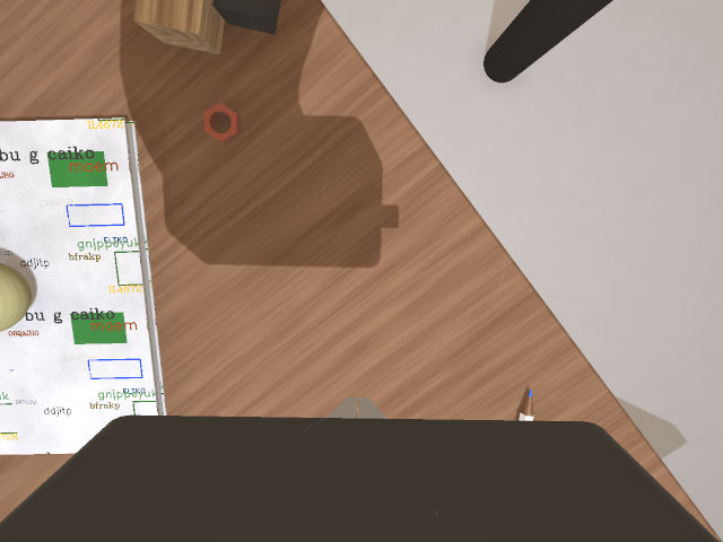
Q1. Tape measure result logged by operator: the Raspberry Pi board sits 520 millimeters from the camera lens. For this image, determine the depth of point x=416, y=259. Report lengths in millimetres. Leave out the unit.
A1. 284

